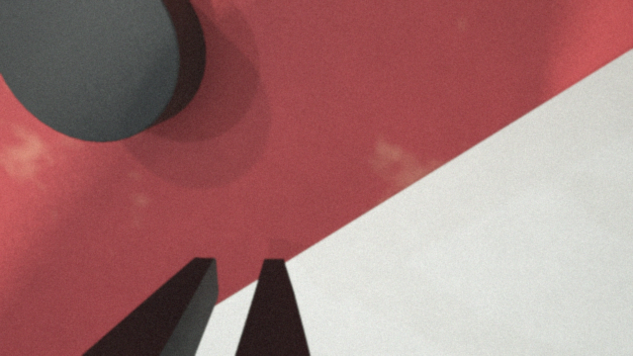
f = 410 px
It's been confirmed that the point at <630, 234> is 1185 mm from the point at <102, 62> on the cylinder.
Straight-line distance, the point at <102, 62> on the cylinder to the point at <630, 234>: 1185 mm.
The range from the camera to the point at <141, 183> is 177 mm.
